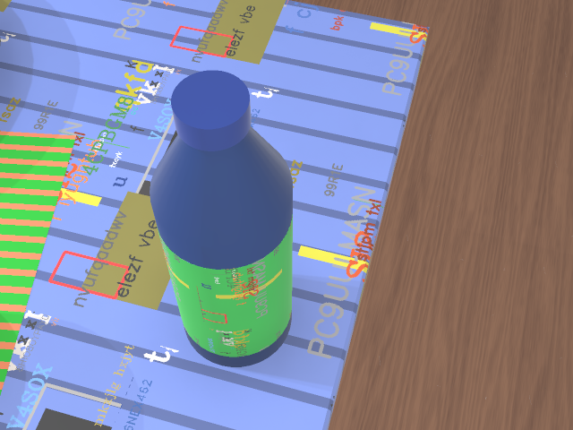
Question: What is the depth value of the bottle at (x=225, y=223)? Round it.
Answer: Close to 31 centimetres.

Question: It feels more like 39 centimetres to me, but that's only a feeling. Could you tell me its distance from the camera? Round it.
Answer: It's roughly 31 centimetres from the lens.

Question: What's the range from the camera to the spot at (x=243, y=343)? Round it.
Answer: It's about 40 centimetres away.

